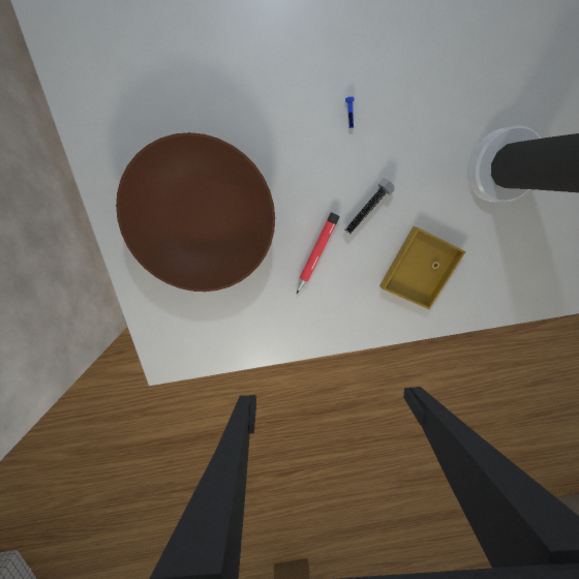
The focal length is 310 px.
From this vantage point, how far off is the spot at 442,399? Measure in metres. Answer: Depth: 1.412 meters.
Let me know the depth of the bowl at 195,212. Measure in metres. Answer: 0.396 meters or so.
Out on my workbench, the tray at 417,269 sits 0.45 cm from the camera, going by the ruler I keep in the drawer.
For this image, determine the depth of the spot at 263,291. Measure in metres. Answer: The spot at 263,291 sits about 0.442 meters away.
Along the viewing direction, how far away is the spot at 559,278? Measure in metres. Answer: 0.47 meters or so.
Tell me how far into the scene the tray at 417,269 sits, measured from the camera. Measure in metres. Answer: It looks closer to 0.445 meters, so I'd double-check that 0.45 cm.
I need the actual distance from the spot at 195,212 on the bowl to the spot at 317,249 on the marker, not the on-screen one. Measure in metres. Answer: It comes to 0.164 meters.
